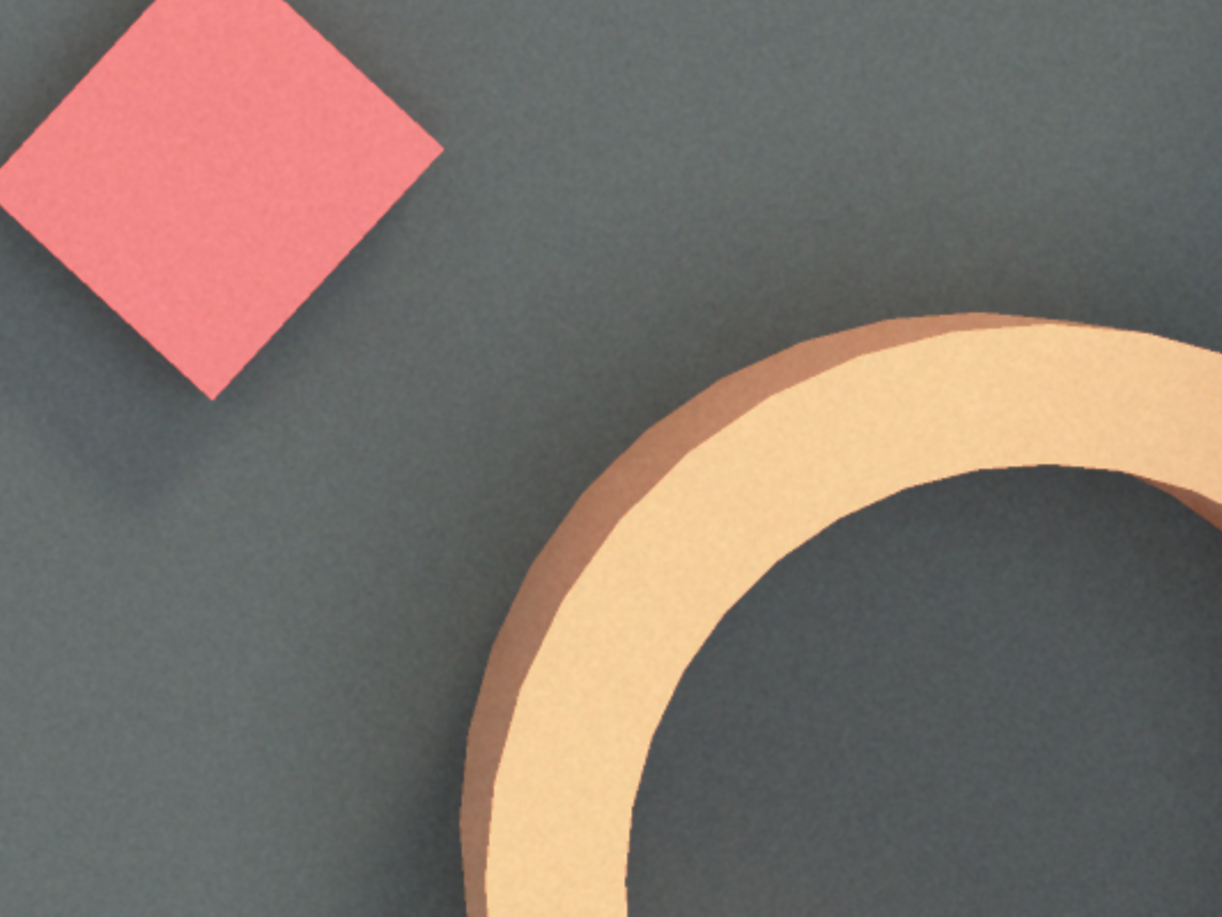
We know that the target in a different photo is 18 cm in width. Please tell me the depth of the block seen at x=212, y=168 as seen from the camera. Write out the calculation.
Physical size: about 3.0 cm
Endpoints: (100, 64), (328, 274)
Apparent size = sqrt((328 - 100)^2 + (274 - 64)^2) = 310 px
Focal length: about 5970 px
Distance from the camera = focal length * physical size / apparent size = 5970 * 3.0 / 310 = 57.8 cm
